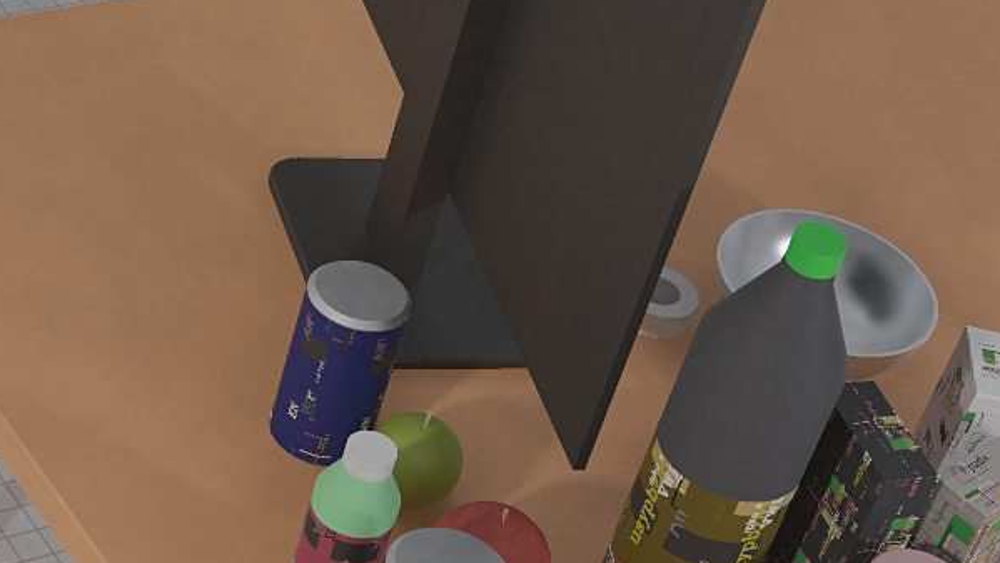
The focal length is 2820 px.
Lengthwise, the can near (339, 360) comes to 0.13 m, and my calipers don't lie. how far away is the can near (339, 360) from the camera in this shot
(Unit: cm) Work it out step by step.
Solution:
Real size = 13.0 cm (as stated)
Endpoints: (307, 463), (369, 264)
Apparent size = √((369 - 307)² + (463 - 264)²) = 208 px
Distance from the camera = focal length · real size / apparent size = 2820 · 13.0 / 208 = 176.2 cm
